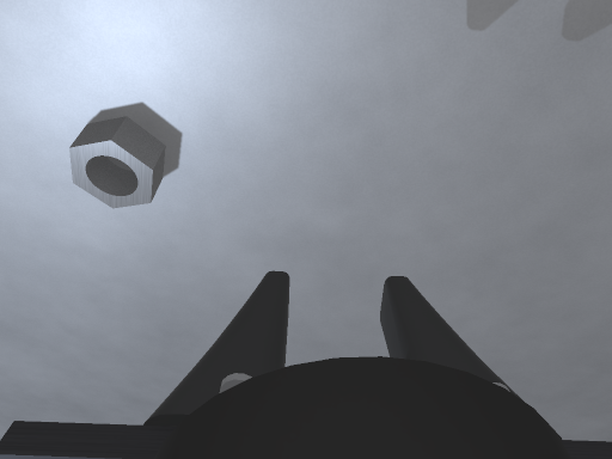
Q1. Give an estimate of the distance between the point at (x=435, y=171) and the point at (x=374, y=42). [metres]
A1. Roughly 0.061 m

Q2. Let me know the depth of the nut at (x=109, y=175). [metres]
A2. Roughly 0.202 m

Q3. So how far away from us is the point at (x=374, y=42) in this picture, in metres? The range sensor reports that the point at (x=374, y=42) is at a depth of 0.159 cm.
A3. About 0.159 m, going by the photo. Is 0.159 cm a typo?

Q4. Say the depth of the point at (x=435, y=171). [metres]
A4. Roughly 0.195 m

